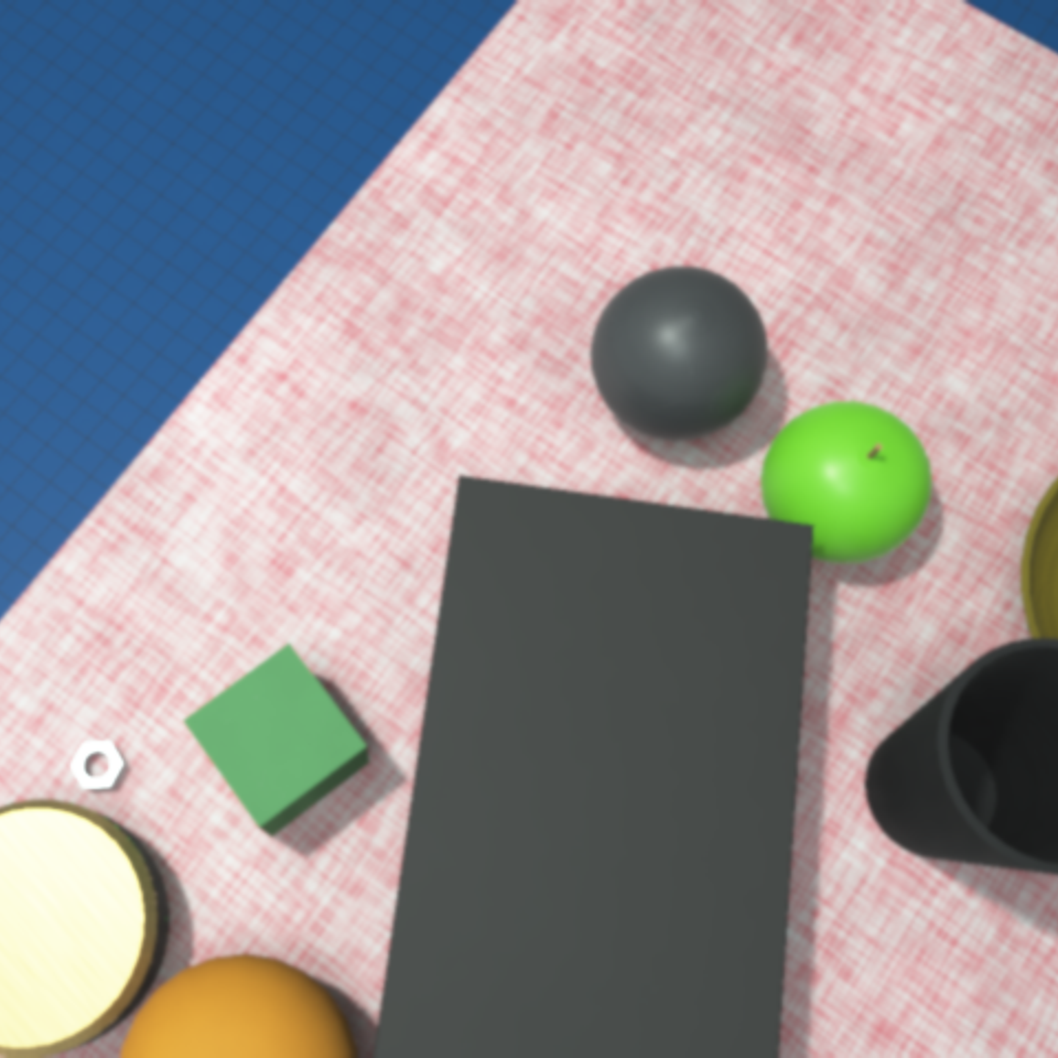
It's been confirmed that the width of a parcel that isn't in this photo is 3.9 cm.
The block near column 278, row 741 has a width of 4.5 cm.
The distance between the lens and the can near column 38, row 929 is 45.8 cm.
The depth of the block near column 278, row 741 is 46.5 cm.
